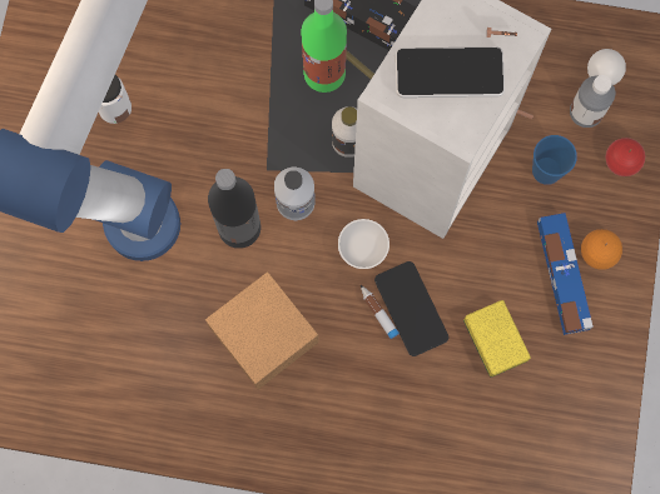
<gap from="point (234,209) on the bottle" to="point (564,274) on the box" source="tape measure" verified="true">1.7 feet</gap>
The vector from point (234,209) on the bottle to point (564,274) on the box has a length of 1.7 feet.
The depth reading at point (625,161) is 6.3 feet.
